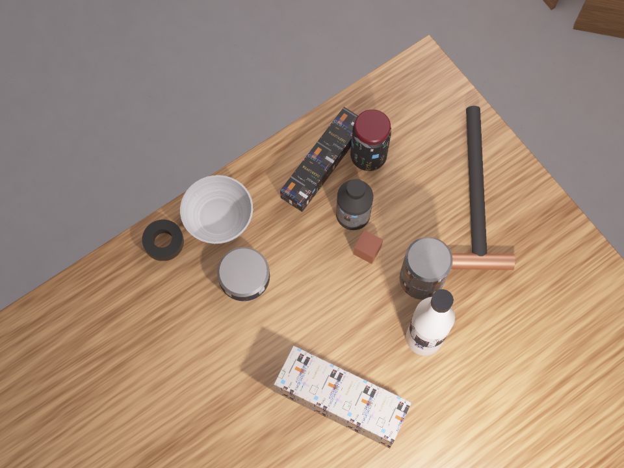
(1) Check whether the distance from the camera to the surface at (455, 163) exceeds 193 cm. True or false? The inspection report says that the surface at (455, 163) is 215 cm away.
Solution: true
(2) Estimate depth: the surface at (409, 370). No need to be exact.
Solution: 199 cm
